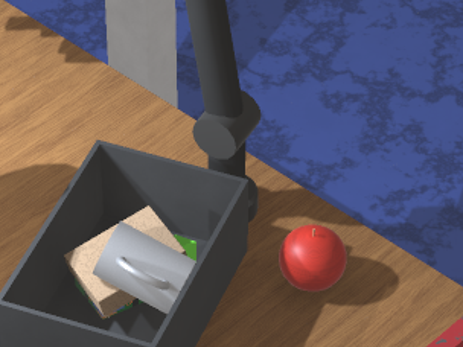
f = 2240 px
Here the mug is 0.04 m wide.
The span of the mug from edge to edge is 0.04 m.
